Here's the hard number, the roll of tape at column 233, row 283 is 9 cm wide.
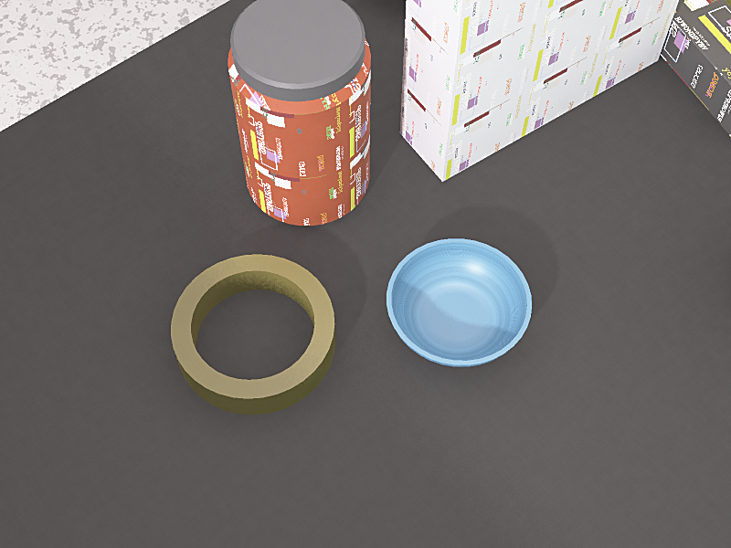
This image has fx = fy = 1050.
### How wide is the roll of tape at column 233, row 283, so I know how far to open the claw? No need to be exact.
9 cm

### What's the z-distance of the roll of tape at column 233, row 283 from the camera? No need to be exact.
61 cm.

